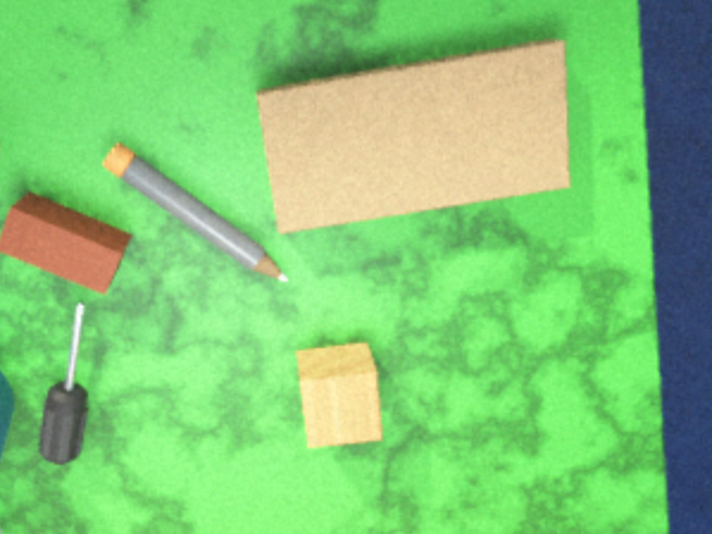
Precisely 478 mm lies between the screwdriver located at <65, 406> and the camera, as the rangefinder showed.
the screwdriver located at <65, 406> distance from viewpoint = 478 mm
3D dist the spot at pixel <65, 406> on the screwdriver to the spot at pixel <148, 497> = 104 mm
